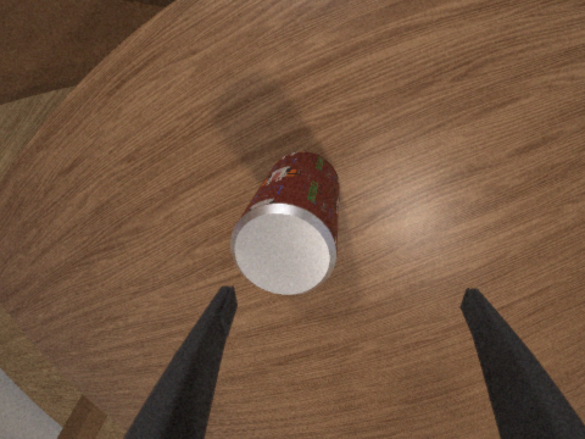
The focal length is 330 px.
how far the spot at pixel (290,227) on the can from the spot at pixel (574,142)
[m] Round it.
0.3 meters
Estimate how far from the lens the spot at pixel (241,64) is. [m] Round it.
0.26 meters
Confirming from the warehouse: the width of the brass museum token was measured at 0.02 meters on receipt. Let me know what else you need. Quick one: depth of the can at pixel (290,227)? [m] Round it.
0.19 meters
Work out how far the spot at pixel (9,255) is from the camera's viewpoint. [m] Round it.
0.44 meters
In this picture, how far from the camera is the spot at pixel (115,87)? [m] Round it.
0.28 meters
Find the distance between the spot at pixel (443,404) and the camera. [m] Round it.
0.44 meters
